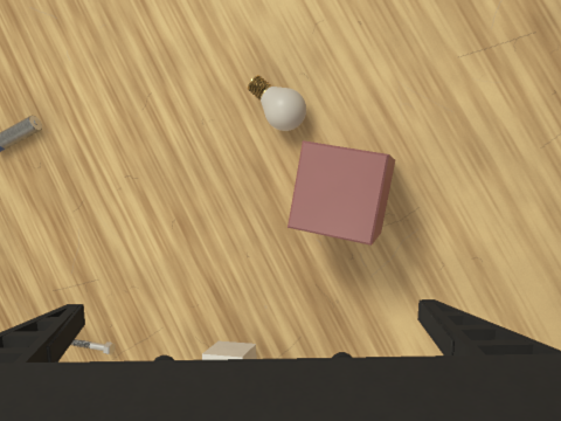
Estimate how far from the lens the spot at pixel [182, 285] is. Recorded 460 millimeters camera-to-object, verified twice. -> 460 millimeters
